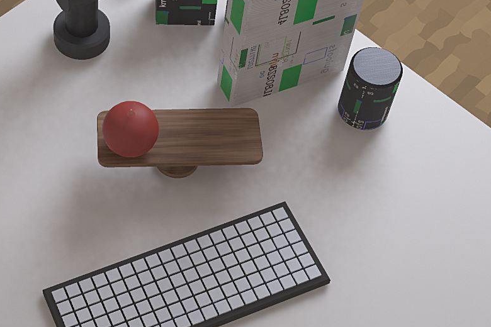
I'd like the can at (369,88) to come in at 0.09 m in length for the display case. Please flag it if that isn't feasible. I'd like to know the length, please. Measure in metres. Somewhere around 0.12 m.
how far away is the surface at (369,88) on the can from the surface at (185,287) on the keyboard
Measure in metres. 0.38 m or so.
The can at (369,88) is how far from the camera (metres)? It's 1.54 m away.
